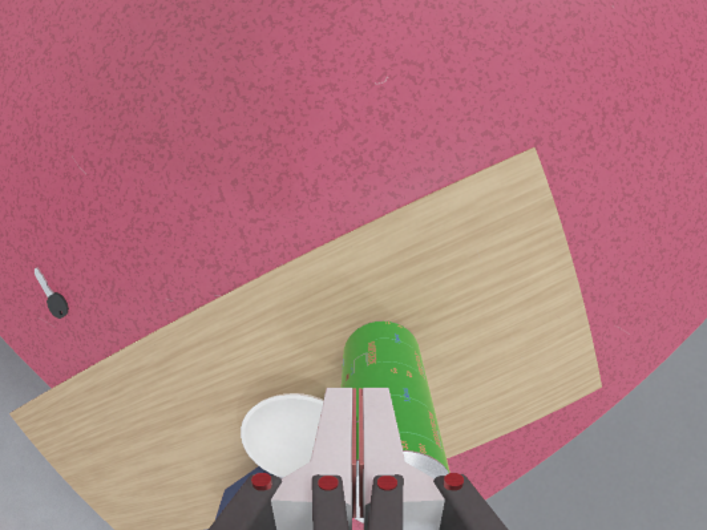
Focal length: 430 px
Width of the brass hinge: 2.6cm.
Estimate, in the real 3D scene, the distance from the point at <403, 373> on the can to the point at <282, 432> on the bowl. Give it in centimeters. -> Around 14.4 cm.
